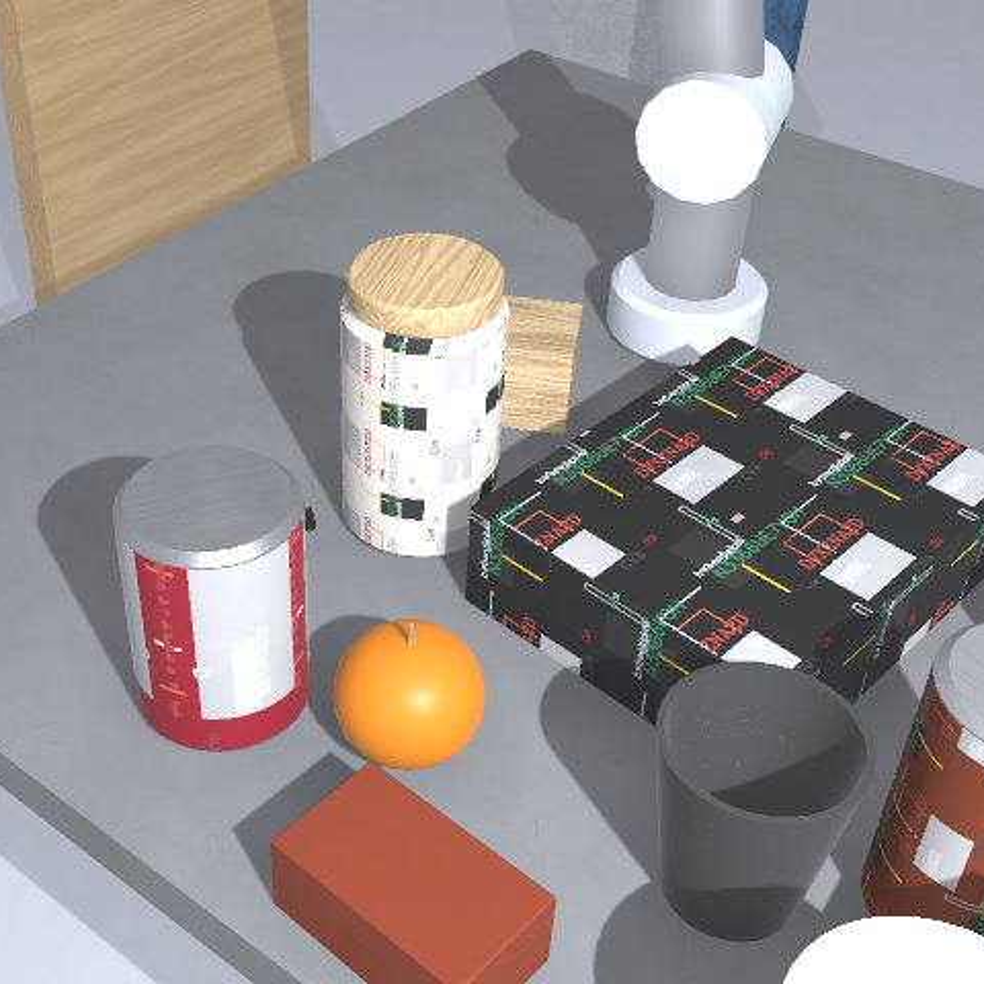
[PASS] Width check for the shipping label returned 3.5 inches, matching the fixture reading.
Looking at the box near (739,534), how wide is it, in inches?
7
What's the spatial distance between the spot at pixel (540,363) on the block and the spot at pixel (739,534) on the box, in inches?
7
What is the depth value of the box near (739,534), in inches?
25
